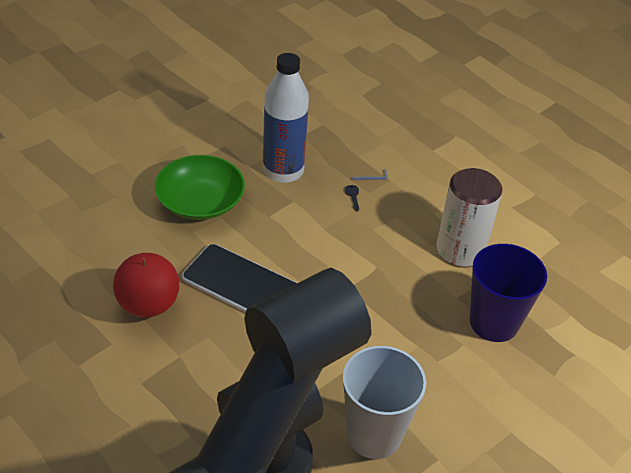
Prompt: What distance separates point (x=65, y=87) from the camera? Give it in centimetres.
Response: 149.1 centimeters

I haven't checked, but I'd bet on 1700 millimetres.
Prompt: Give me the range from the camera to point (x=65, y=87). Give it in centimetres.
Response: 149.1 centimeters

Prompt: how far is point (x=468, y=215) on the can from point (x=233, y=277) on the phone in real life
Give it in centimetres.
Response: 30.4 centimeters

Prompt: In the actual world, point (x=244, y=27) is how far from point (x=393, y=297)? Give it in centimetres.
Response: 61.8 centimeters

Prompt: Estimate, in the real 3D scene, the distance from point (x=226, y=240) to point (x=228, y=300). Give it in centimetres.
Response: 11.1 centimeters

